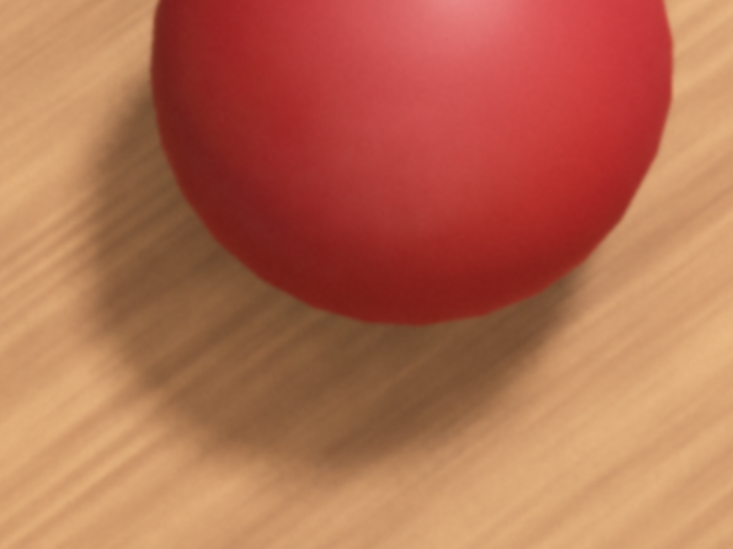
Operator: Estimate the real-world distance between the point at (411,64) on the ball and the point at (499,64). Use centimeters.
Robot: 0.9 centimetres.
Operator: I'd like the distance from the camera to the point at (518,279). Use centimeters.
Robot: 29.2 centimetres.
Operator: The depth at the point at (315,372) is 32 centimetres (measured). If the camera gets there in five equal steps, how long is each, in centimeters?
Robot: 6.4 centimetres.
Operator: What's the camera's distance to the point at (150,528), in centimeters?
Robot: 31.4 centimetres.
